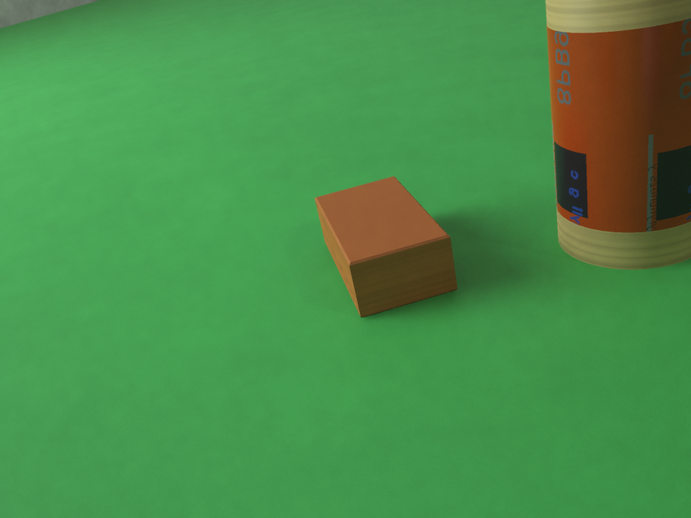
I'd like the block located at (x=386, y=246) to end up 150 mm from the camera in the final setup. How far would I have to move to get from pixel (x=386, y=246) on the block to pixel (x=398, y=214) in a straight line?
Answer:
~27 mm
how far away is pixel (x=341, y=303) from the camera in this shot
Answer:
I'd estimate 252 mm.
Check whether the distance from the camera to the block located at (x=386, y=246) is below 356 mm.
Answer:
yes
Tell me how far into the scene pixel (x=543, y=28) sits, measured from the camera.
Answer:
Pixel (x=543, y=28) sits about 620 mm away.
